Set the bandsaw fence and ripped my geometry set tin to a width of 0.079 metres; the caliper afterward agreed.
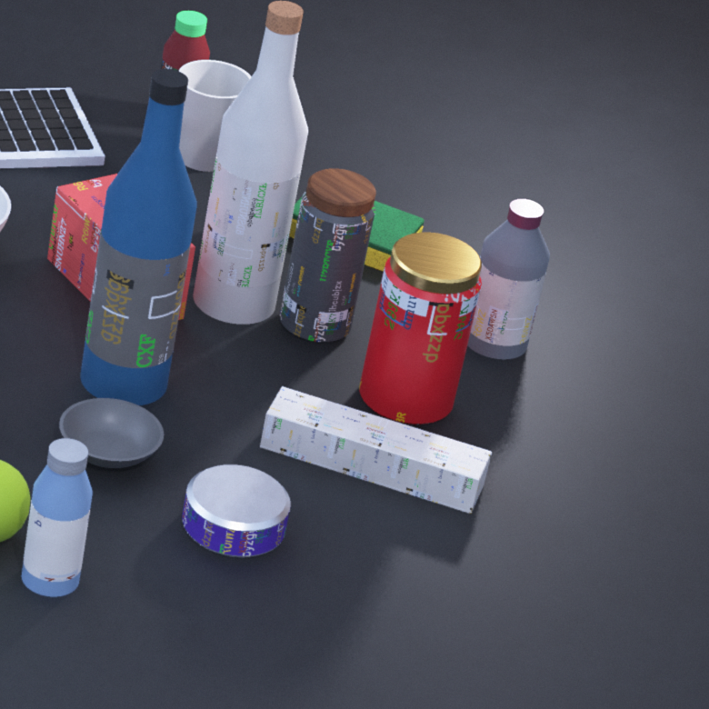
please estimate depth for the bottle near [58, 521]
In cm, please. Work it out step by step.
Real size ≈ 4.4 cm
Endpoints: (30, 513), (87, 521)
Apparent size = √((87 − 30)² + (521 − 513)²) = 58 px
Focal length ≈ 2830 px
Distance = focal length × real size ÷ apparent size = 2830 × 4.4 ÷ 58 = 214.7 cm
